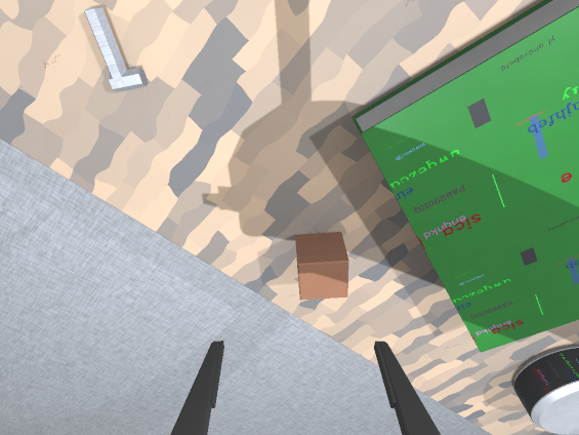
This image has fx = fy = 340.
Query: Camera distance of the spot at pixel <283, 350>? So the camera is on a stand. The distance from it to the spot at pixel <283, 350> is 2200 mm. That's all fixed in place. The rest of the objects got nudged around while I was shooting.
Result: 2200 mm
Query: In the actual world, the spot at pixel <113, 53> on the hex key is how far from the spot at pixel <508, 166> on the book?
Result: 282 mm
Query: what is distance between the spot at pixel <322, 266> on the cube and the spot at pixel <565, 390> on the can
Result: 326 mm
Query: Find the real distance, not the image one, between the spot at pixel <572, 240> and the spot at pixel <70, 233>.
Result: 1912 mm
